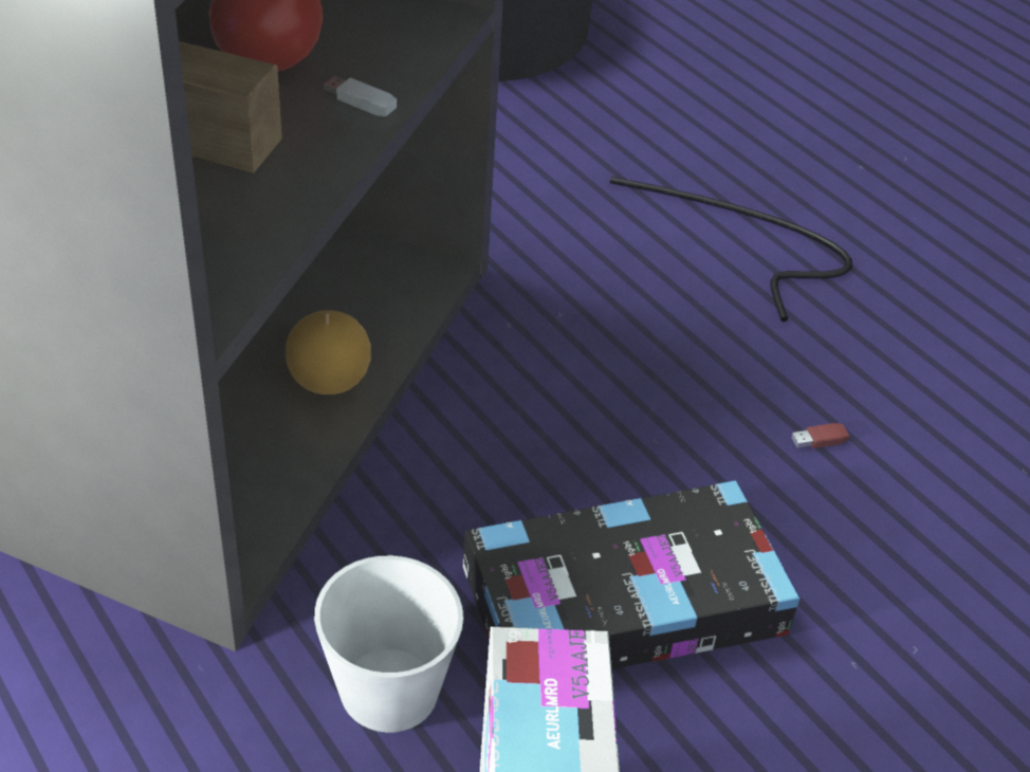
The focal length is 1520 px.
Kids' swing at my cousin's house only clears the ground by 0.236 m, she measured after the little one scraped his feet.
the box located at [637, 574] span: 0.193 m
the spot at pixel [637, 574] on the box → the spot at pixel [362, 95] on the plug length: 0.352 m
